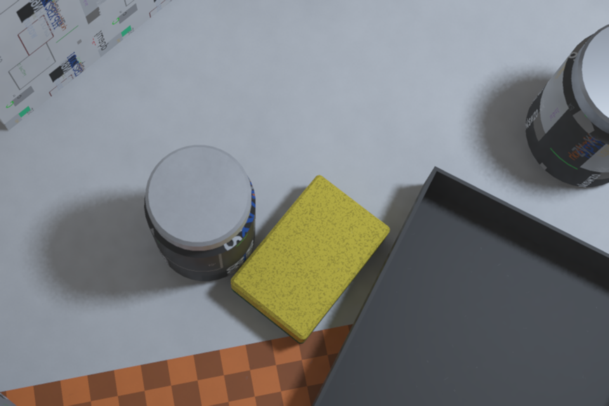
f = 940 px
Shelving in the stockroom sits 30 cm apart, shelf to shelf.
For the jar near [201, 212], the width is 6.4 cm.
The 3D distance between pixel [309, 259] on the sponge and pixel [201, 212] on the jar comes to 9.7 cm.
